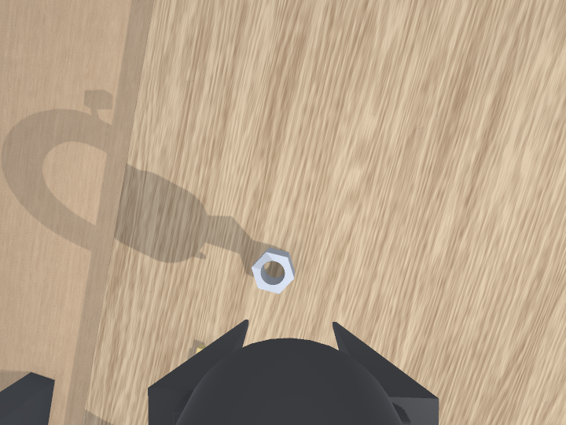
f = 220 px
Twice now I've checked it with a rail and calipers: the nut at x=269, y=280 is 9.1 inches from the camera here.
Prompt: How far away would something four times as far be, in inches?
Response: 36.4 inches.

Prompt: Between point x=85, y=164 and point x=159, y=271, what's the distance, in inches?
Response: 38.4 inches.

